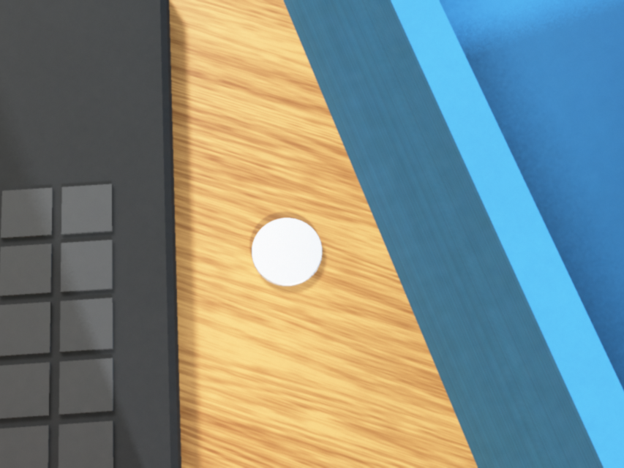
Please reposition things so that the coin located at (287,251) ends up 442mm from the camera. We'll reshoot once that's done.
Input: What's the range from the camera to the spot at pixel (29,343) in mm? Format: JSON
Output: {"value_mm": 314}
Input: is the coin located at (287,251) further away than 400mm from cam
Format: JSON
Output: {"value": false}
